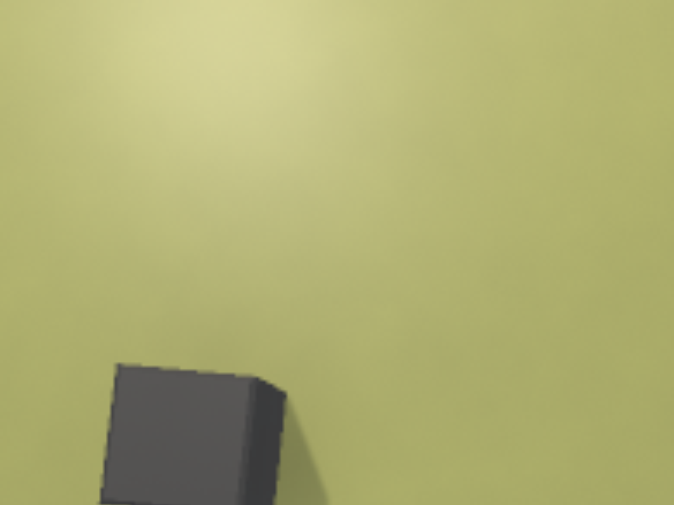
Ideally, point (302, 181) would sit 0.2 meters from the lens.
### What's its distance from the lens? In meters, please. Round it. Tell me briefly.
Somewhere near 0.27 meters.

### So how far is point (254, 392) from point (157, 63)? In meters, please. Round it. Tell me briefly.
Straight line: 0.12 meters.

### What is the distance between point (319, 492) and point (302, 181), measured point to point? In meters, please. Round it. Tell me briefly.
Approximately 0.09 meters.

